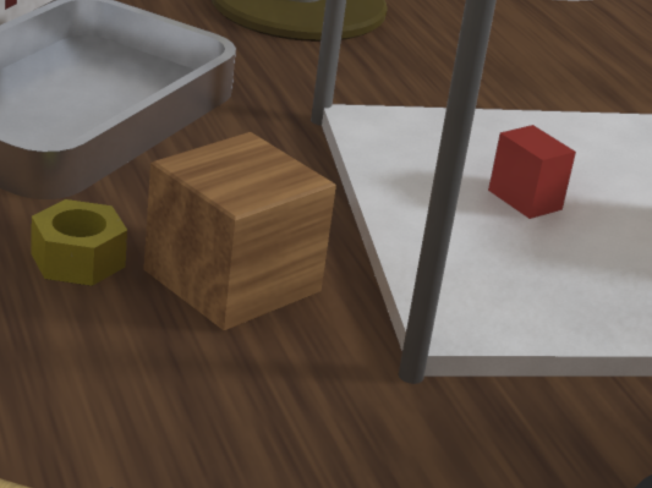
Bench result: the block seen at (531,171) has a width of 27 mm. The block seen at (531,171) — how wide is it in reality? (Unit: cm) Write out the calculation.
Real span: about 2.7 cm, as given
So the width is 2.7 cm.
